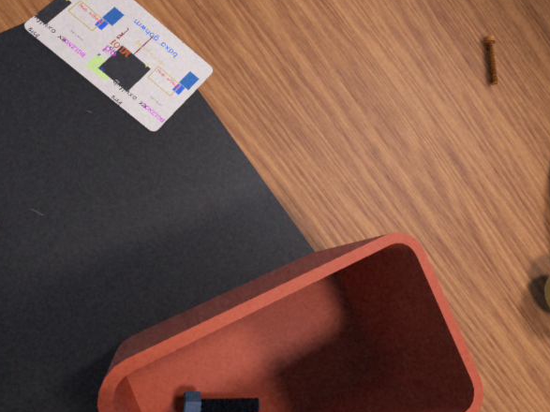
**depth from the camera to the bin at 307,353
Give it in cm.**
25.3 cm.

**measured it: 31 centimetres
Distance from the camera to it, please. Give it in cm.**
31 cm.

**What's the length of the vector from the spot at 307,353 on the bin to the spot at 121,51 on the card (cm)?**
24.3 cm.

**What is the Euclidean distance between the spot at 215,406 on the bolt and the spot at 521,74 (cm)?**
39.2 cm.

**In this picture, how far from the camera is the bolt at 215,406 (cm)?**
27.7 cm.

